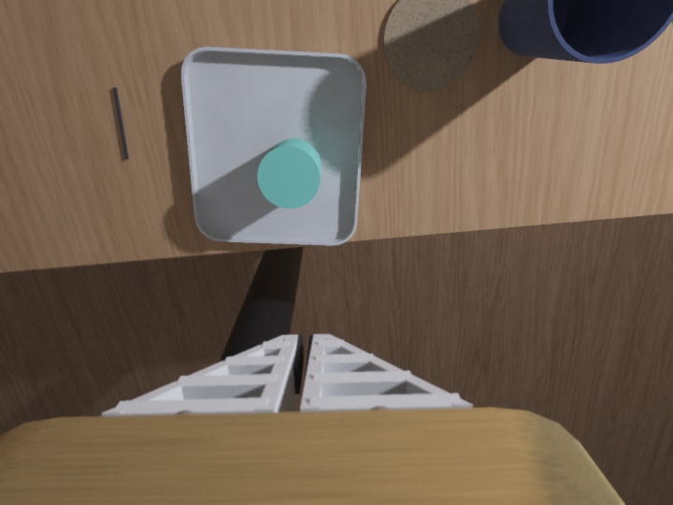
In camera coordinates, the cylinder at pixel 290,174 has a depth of 32.9 cm.
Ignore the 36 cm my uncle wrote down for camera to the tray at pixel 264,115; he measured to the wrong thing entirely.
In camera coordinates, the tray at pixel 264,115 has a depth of 37 cm.
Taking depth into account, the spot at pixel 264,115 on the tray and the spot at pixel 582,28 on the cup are 28.3 cm apart.
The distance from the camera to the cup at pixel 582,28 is 32.5 cm.
